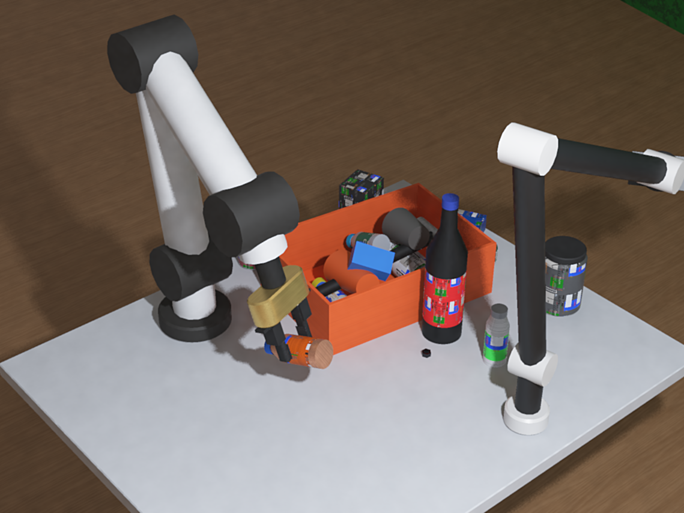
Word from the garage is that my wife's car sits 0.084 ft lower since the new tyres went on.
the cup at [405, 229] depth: 7.9 ft
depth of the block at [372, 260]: 7.6 ft
